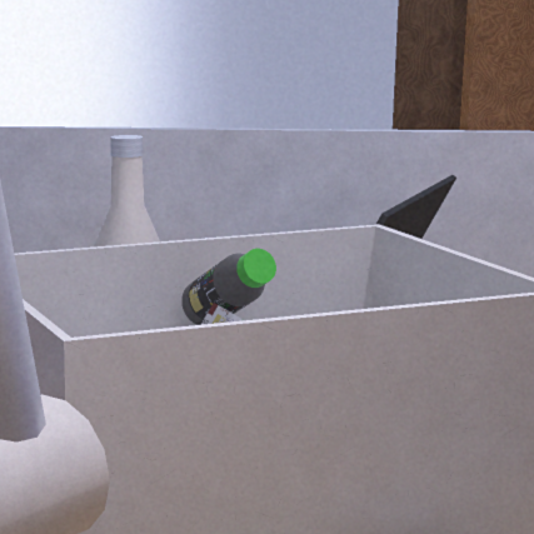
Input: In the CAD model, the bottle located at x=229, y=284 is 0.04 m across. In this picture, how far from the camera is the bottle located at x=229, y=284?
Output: That's 1.17 m.
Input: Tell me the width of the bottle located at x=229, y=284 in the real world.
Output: Using the given value, 0.04 m.
